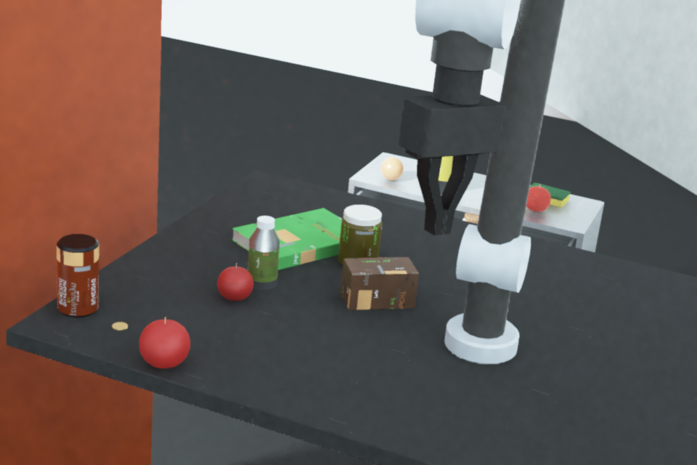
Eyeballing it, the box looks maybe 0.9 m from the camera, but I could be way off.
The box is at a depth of 2 m.
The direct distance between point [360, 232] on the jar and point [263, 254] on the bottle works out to 0.2 m.
